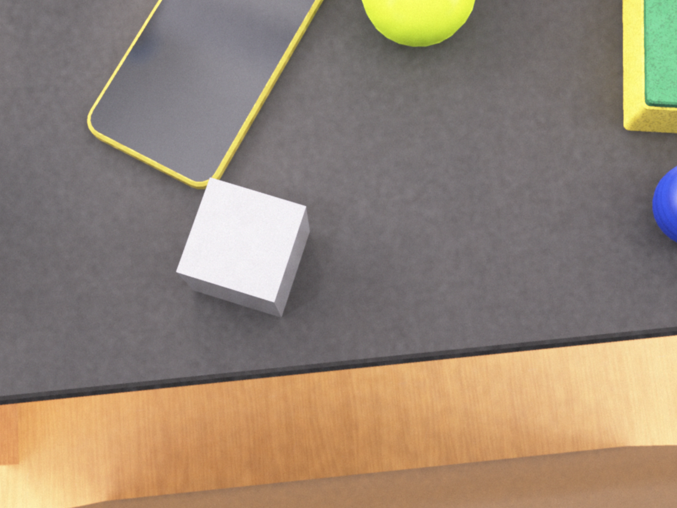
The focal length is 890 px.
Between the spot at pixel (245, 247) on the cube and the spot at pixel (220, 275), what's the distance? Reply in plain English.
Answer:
As the crow flies, the spot at pixel (245, 247) on the cube to the spot at pixel (220, 275) is 1.7 cm.
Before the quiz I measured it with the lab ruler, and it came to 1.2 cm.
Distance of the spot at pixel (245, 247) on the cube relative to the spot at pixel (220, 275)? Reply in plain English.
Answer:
Straight-line distance, the spot at pixel (245, 247) on the cube to the spot at pixel (220, 275): 1.2 cm.
